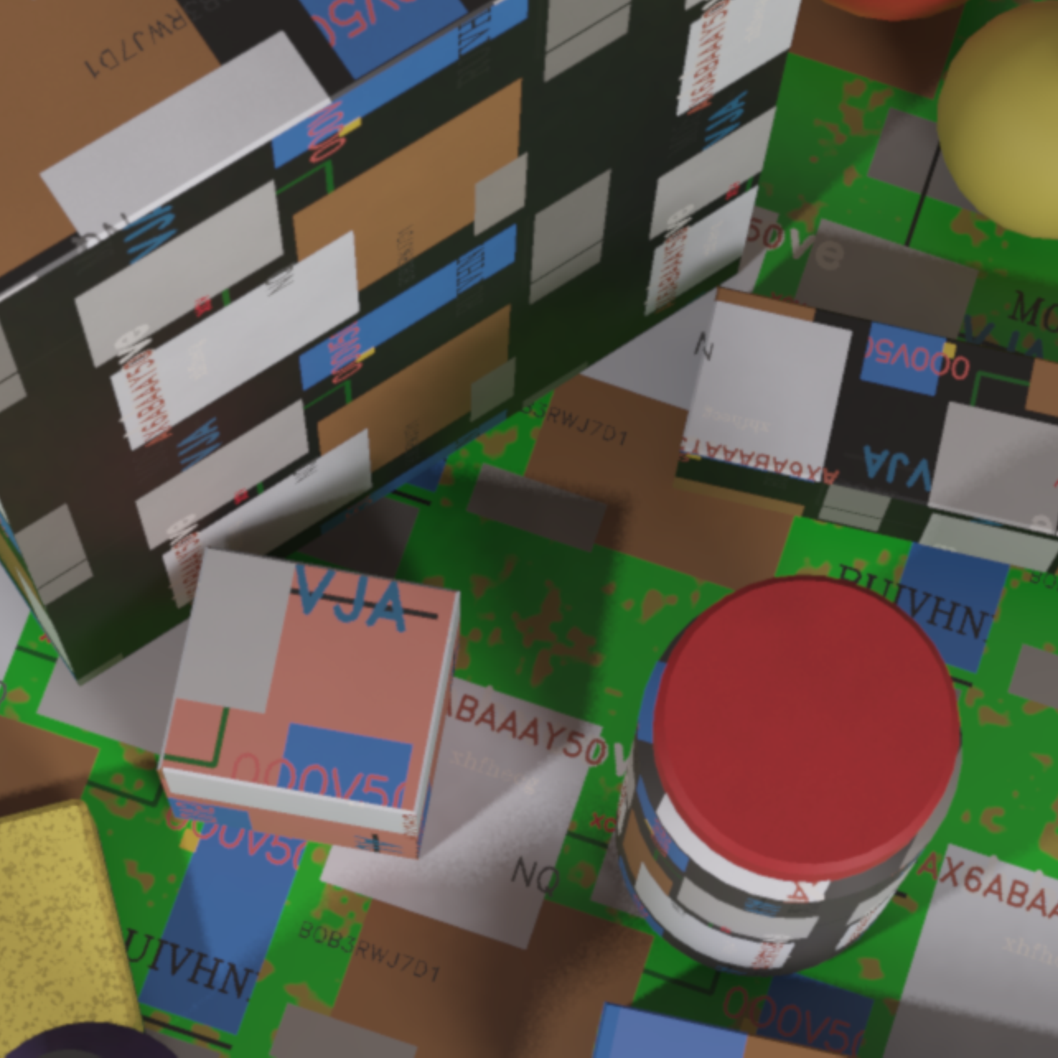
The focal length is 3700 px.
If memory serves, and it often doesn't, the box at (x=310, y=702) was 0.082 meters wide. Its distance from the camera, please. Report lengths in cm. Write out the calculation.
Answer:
Real size: about 6.6 cm
Endpoints: (177, 679), (443, 726)
Size in pixels = sqrt((443 - 177)^2 + (726 - 679)^2) = 270 px
Depth = focal length * real size / size in pixels = 3700 * 6.6 / 270 = 90.4 cm
